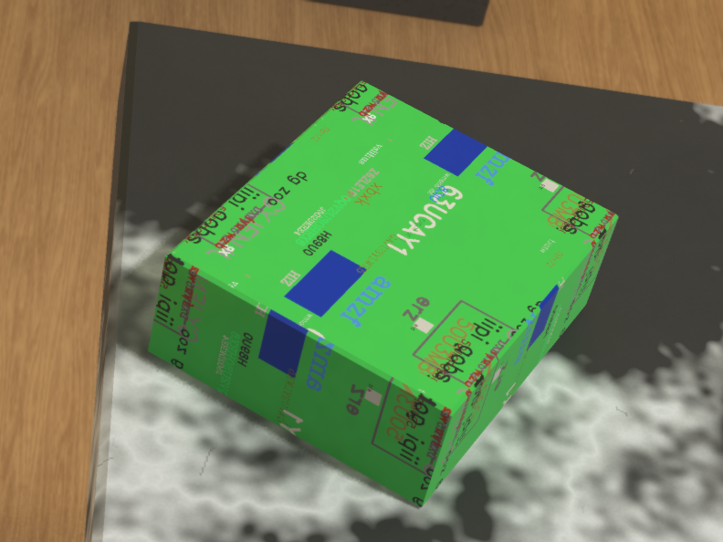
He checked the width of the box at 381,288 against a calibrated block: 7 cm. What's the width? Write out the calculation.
True size ~ 7.0 cm (as stated)
So the width is 7.0 cm.
